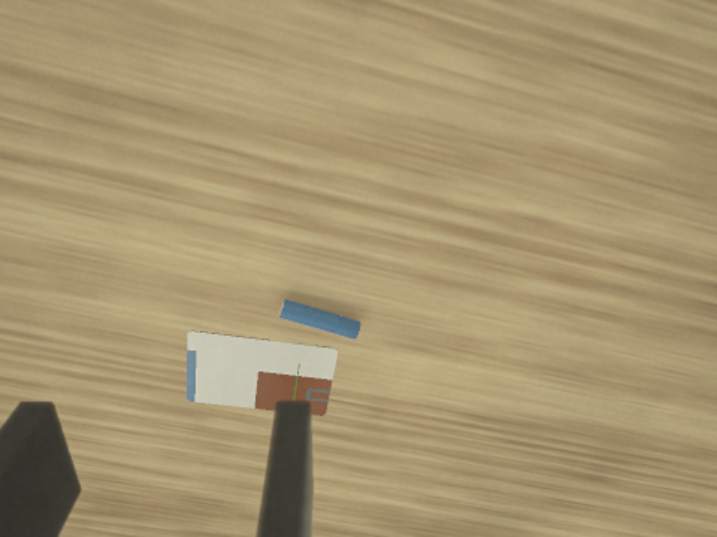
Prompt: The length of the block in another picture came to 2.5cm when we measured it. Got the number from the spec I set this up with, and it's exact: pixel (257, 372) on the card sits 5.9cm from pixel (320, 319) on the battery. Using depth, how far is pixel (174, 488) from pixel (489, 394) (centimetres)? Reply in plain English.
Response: From pixel (174, 488) to pixel (489, 394) it is 22.3cm.

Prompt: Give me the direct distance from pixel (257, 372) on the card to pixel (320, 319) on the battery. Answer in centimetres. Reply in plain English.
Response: Between pixel (257, 372) on the card and pixel (320, 319) on the battery, the distance is 5.9cm.

